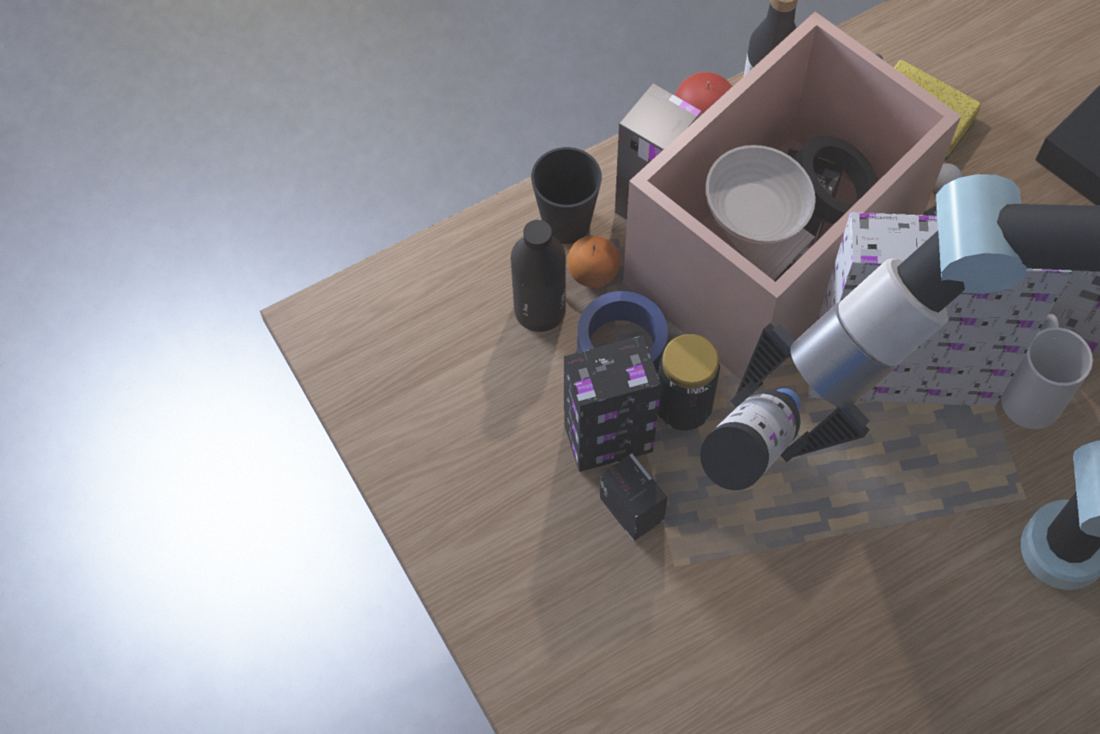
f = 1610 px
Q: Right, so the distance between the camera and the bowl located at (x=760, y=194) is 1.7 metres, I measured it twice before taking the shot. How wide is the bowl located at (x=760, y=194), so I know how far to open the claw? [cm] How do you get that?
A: Depth = 170.0 cm (from the question)
Edge pixels: (706, 194), (814, 194)
Span in pixels = 814 - 706 = 108 px
True span = depth * span in pixels / focal length = 170.0 * 108 / 1610 = 11.4 cm
